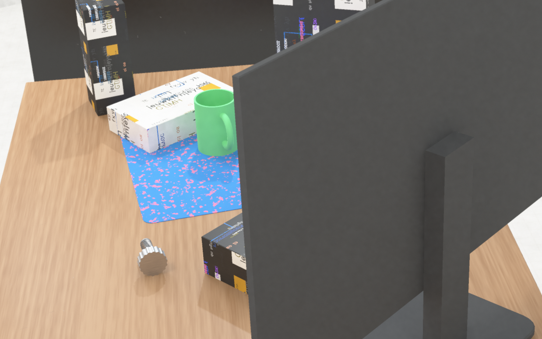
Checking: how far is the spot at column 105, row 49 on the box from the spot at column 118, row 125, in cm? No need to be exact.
13
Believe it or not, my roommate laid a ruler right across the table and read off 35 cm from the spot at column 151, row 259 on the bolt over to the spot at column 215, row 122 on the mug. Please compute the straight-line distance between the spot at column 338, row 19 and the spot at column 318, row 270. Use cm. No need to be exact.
89
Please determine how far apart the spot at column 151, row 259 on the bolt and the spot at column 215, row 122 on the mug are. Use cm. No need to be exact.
35
